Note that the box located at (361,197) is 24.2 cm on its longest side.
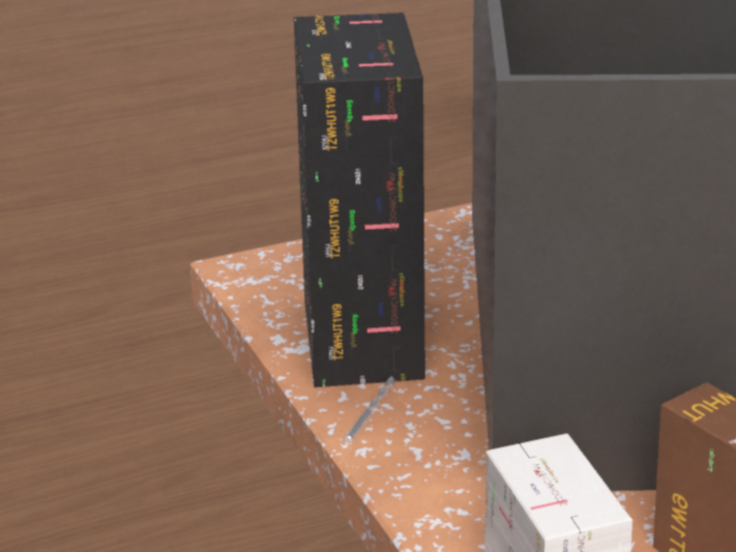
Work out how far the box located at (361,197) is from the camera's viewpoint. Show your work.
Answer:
True size ~ 24.2 cm, as given
Edge pixels: (357, 15), (371, 382)
Size in the image = sqrt((371 - 357)**2 + (382 - 15)**2) = 367 px
Focal length ~ 1800 px
Distance from the camera = focal length * true size / size in the image = 1800 * 24.2 / 367 = 118.7 cm
